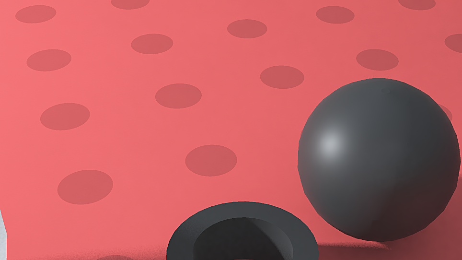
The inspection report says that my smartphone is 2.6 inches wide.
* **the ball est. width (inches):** 2.2
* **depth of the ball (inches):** 10.2
